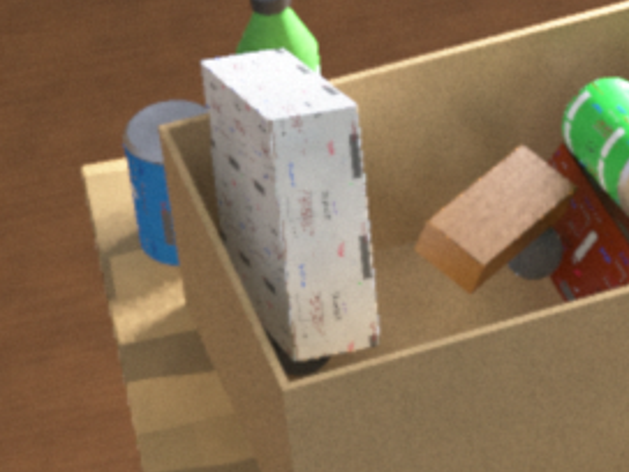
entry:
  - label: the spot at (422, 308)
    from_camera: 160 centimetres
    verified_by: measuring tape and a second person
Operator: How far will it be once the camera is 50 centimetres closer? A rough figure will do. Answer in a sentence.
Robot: Going by the figure you gave, it's 110 centimetres.
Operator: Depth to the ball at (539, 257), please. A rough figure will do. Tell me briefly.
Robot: 154 centimetres from the camera.
